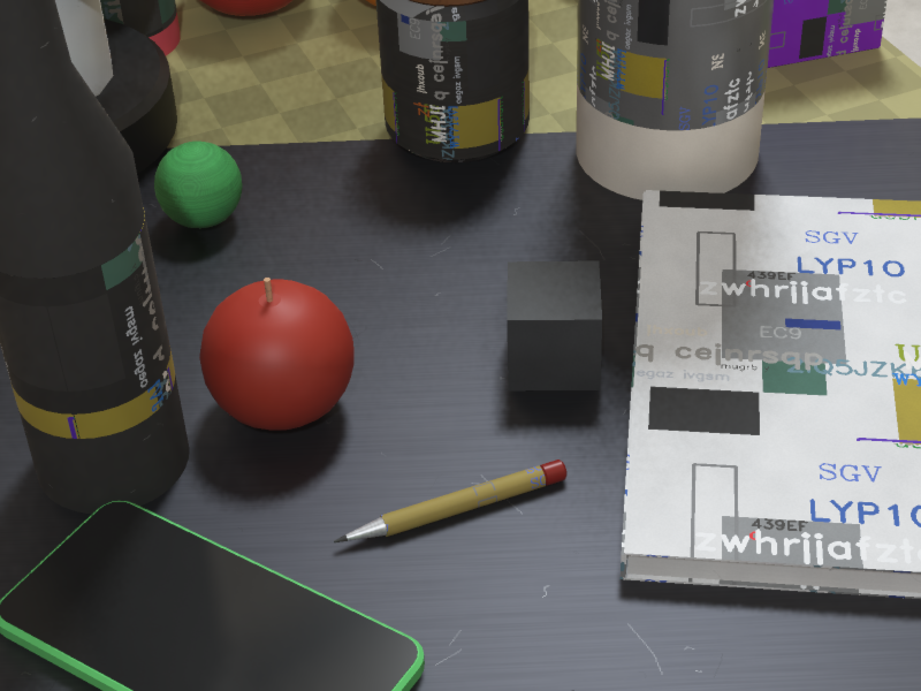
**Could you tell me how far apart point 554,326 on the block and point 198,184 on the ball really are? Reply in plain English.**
About 18.8 cm.

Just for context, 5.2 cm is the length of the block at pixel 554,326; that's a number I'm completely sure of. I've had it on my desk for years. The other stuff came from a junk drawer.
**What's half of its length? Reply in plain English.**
That comes to 2.6 cm.

